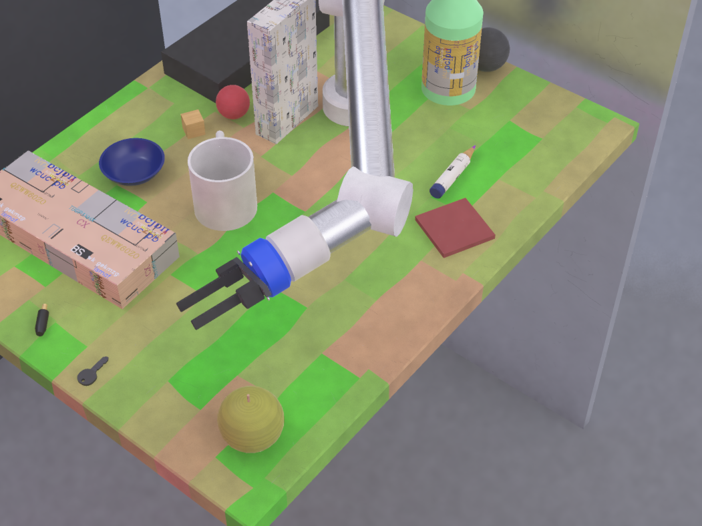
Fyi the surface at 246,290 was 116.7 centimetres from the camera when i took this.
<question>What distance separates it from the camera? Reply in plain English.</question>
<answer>It's 116.7 centimetres away.</answer>
